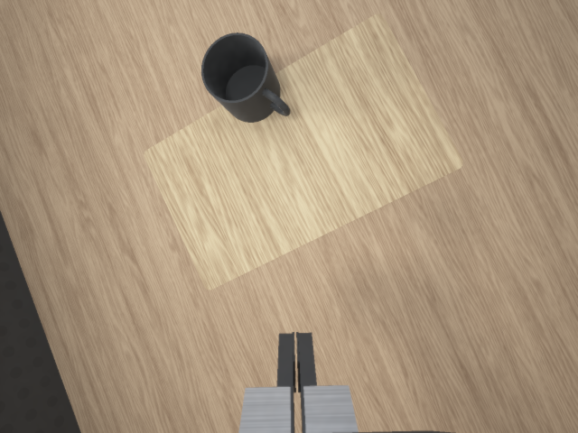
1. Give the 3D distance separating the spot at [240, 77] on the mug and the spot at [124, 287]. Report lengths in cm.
Estimated: 39 cm.
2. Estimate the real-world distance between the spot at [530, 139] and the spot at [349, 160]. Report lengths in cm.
The distance is about 24 cm.
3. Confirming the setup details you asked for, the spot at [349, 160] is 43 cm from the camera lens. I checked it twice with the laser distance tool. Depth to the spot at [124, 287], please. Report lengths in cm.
The depth is 49 cm.
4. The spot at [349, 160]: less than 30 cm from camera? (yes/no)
No.
